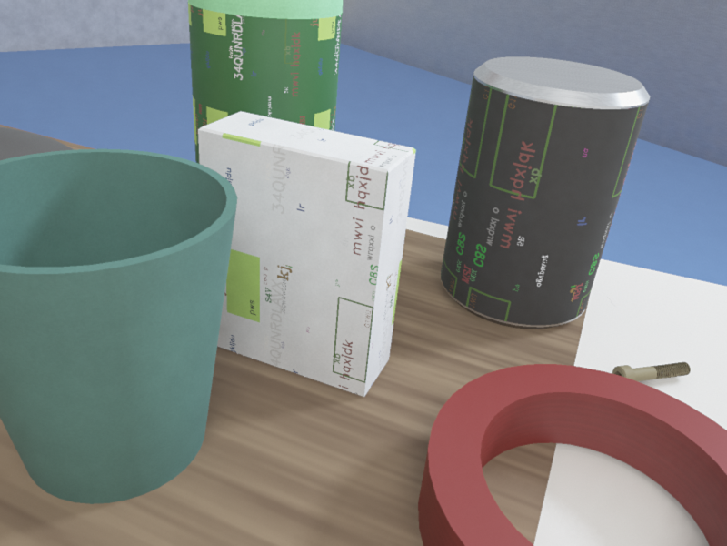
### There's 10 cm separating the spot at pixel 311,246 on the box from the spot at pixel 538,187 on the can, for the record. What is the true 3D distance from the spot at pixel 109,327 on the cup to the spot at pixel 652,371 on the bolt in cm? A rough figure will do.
22 cm

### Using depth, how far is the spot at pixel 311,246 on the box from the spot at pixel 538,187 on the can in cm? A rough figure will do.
10 cm

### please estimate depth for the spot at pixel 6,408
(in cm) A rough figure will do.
17 cm

